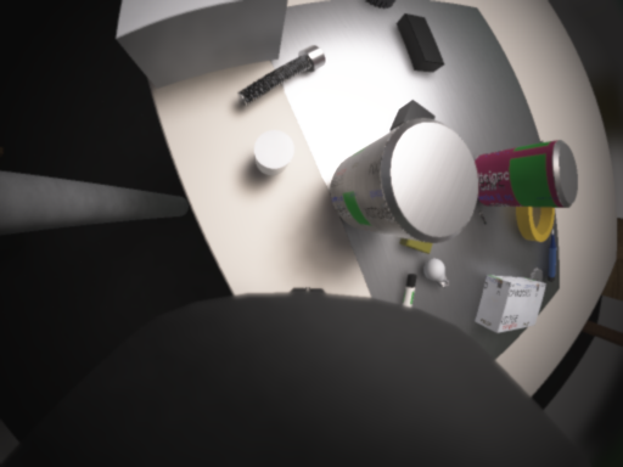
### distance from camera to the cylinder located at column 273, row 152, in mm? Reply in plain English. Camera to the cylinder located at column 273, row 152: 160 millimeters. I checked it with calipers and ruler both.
Seen from the camera, the cylinder located at column 273, row 152 lies at a depth of 160 millimeters.

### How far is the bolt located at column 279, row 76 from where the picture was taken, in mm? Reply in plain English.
The bolt located at column 279, row 76 sits 172 millimeters from the camera.

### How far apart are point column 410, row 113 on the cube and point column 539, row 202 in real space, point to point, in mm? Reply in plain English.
A string stretched from point column 410, row 113 on the cube to point column 539, row 202 would measure 139 millimeters.

